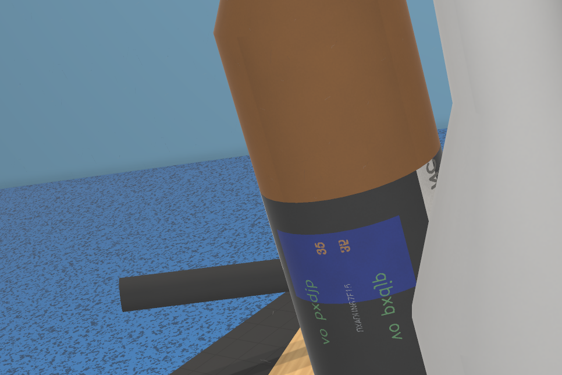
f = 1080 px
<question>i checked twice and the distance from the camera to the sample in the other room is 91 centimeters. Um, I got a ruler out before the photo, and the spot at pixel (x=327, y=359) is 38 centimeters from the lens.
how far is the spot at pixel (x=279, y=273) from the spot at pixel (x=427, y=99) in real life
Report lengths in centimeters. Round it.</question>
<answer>17 centimeters</answer>
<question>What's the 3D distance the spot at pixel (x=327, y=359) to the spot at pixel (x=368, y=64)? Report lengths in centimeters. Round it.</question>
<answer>11 centimeters</answer>
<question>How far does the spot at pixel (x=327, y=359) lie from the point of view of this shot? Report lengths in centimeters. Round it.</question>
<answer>38 centimeters</answer>
